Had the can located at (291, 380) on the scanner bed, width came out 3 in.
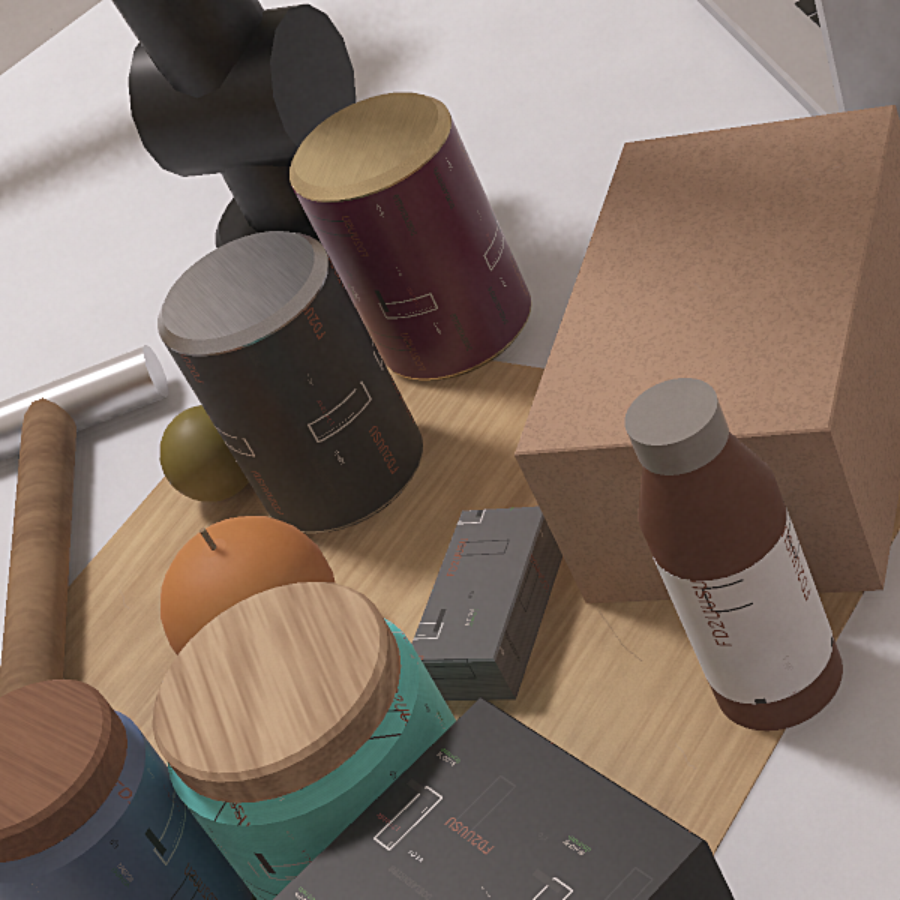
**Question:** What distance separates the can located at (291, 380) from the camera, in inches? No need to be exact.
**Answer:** 32

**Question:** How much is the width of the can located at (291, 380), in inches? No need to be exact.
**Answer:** 3

